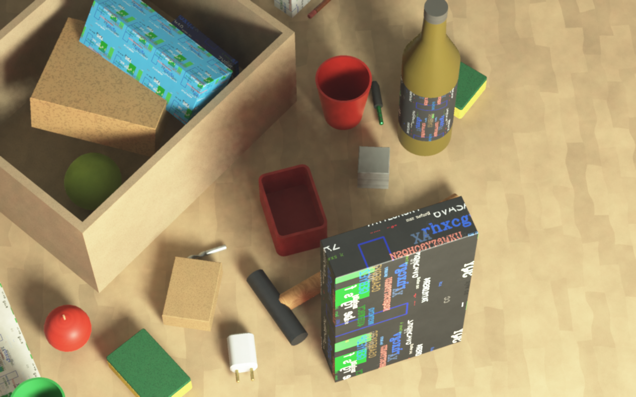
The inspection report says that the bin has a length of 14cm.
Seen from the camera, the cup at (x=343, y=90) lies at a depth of 284cm.
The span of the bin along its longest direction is 14cm.
